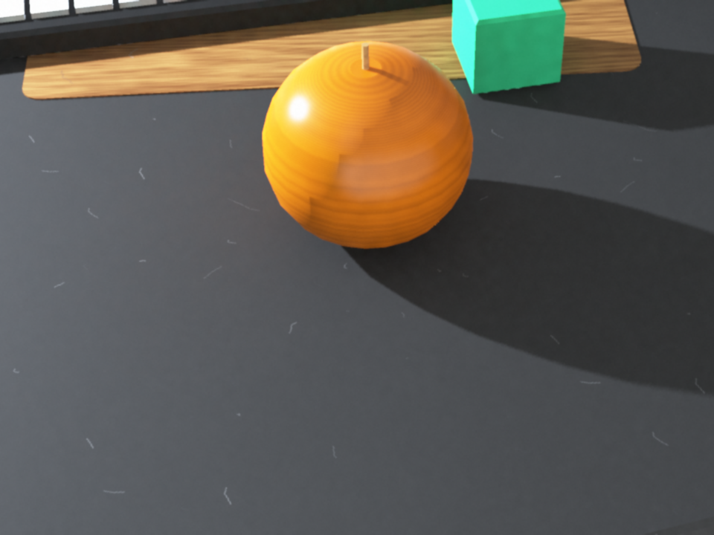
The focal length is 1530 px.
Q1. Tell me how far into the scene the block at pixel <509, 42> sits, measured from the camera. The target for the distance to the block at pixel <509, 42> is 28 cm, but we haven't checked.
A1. 62.1 cm

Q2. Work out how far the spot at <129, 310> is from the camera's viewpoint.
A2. 55.5 cm

